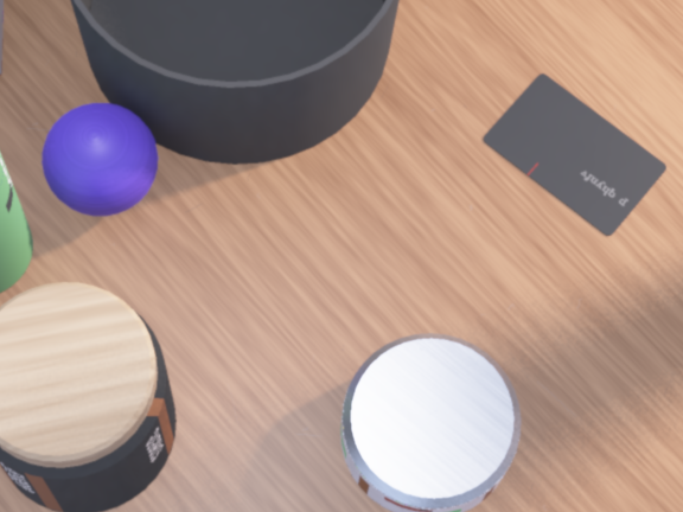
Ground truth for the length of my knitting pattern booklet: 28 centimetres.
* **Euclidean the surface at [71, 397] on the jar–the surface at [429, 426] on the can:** 17.1 centimetres.
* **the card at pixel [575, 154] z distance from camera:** 83.6 centimetres.
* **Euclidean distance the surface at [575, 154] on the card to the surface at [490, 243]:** 7 centimetres.
